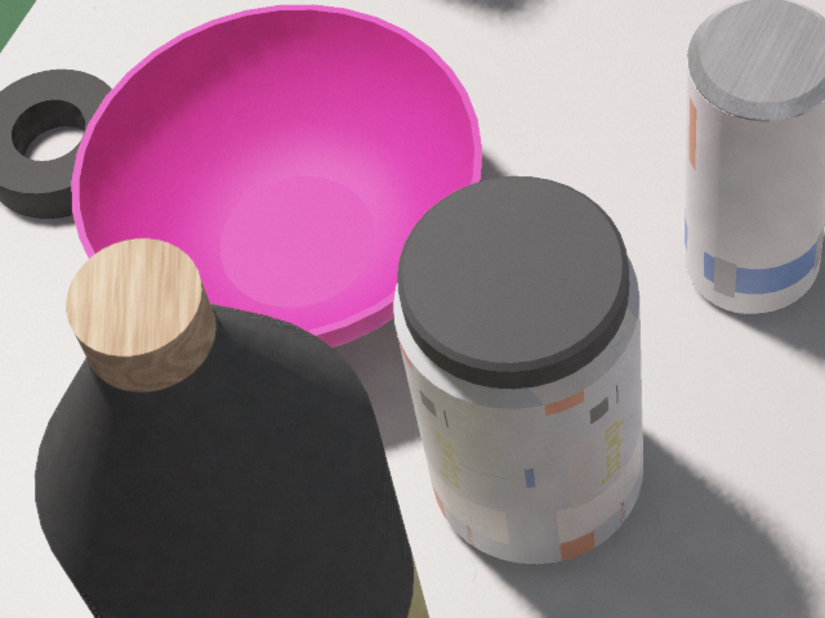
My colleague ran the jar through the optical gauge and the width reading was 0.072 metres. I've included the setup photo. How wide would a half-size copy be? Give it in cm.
3.6cm
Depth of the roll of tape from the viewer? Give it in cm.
77.5cm
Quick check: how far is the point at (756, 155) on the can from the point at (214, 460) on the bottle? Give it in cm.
26.8cm
